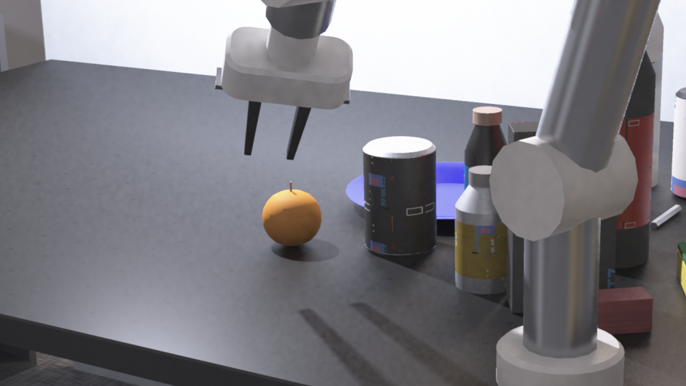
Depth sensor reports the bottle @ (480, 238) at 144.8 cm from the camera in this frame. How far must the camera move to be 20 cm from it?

124.8 cm.

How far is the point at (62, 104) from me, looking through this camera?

244.2 cm.

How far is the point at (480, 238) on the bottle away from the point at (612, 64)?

39.7 cm.

